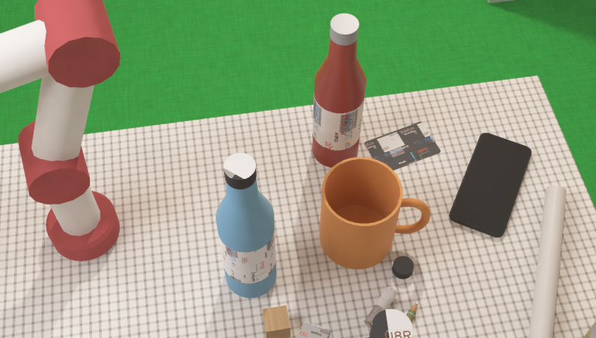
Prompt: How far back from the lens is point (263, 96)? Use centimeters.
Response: Its depth is about 204.9 cm.

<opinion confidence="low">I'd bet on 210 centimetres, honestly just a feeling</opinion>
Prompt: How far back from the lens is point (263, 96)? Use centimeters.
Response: It's roughly 204.9 cm from the lens.

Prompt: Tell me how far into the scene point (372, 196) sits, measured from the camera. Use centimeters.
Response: Around 94 cm.

